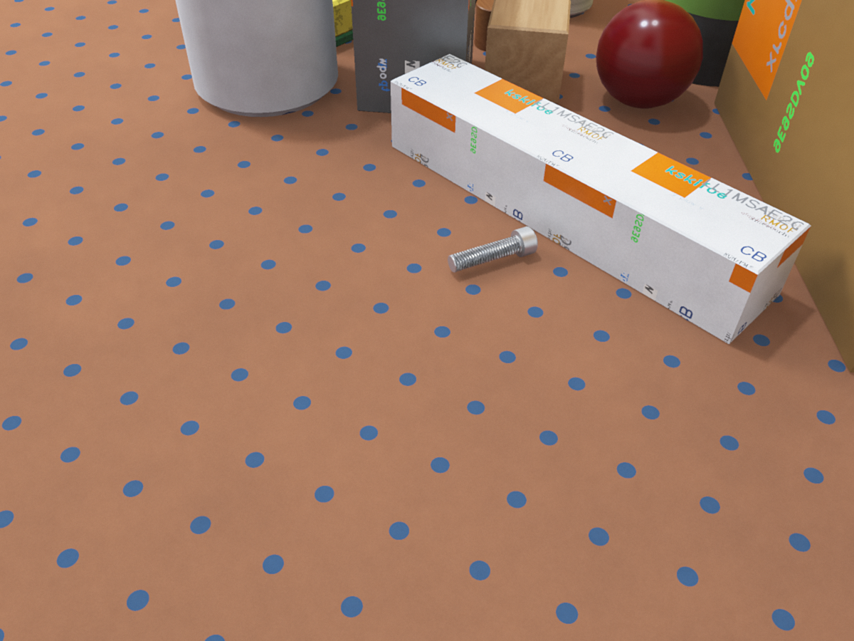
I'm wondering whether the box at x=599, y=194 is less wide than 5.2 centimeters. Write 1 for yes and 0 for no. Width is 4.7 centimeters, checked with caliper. 1
